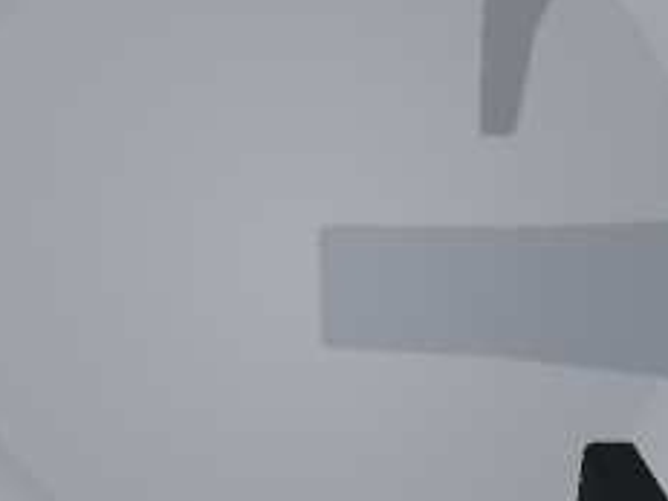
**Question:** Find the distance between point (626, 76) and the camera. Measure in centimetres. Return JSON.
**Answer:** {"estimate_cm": 17}

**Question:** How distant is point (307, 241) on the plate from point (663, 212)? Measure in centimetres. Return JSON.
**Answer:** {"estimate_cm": 6}

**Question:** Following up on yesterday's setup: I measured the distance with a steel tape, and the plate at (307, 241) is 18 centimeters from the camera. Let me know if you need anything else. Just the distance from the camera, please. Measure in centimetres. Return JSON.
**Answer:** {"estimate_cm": 18}

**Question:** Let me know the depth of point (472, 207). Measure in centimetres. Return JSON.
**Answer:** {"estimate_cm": 18}

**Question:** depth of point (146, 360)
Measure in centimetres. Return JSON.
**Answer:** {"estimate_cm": 19}

